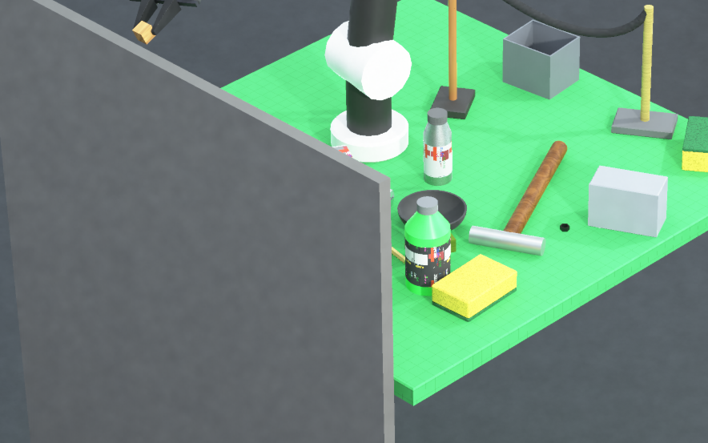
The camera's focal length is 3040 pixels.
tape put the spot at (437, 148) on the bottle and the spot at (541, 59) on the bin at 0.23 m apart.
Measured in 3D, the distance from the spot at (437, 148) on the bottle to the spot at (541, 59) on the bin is 0.23 m.
